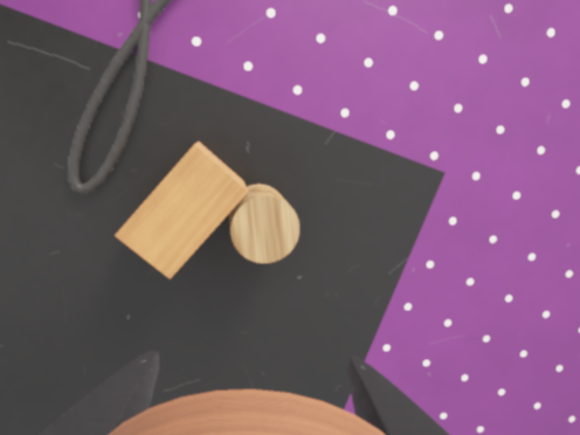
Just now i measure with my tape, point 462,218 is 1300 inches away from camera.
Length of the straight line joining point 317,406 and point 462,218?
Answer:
9 inches.
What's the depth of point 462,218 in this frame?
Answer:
Roughly 11 inches. The 1300 inches figure must have the wrong number or unit.
